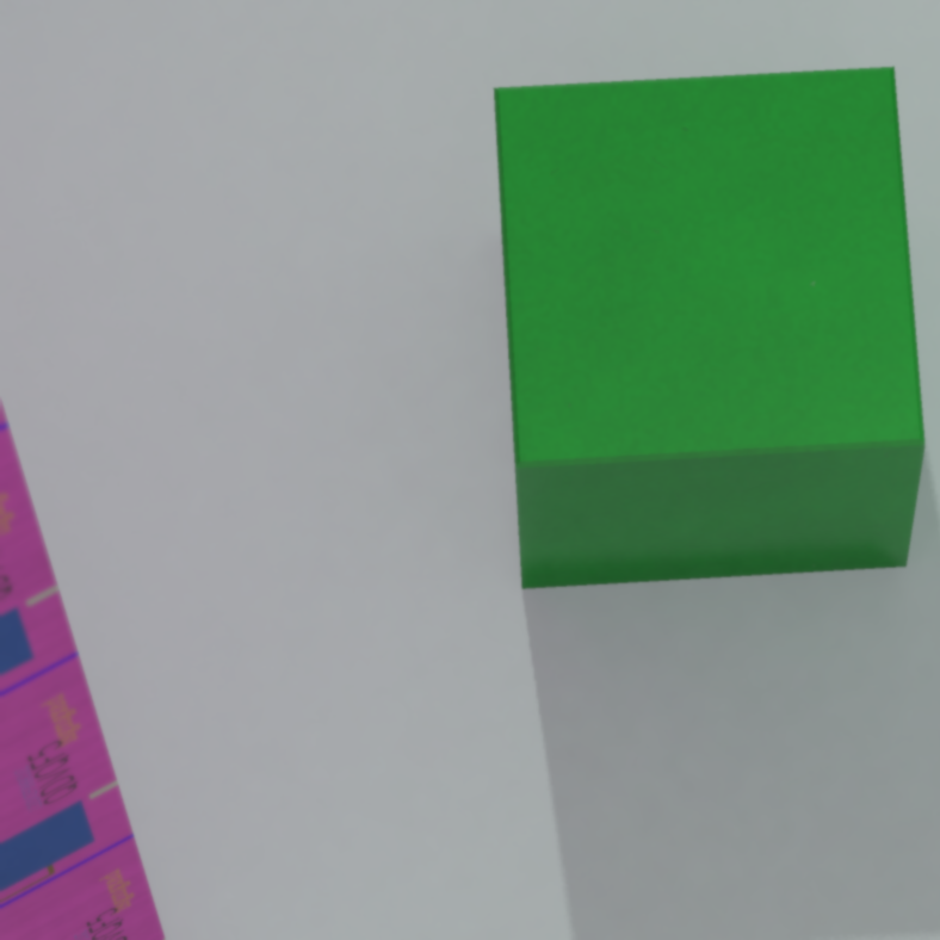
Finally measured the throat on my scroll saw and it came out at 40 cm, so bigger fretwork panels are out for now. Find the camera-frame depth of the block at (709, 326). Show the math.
True size ≈ 4.1 cm
Edge pixels: (507, 338), (914, 315)
Apparent size = √((914 − 507)² + (338 − 315)²) = 408 px
Focal length ≈ 5770 px
Distance = focal length × true size / apparent size = 5770 × 4.1 / 408 = 58.0 cm
